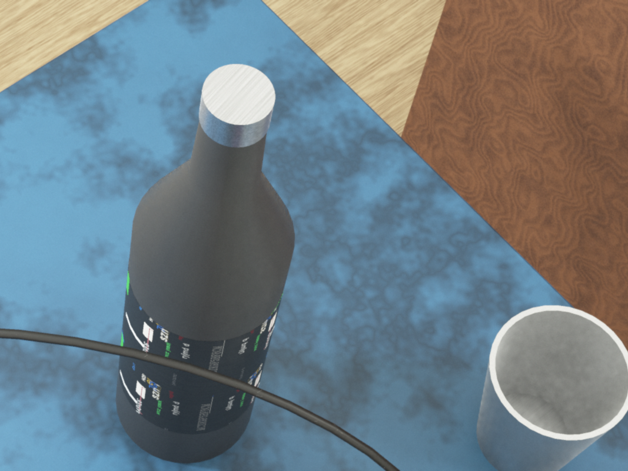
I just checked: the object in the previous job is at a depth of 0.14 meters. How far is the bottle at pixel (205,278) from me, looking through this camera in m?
0.796
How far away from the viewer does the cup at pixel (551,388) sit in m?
1
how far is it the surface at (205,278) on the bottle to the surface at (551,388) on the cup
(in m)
0.282
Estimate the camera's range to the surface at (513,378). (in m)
0.994
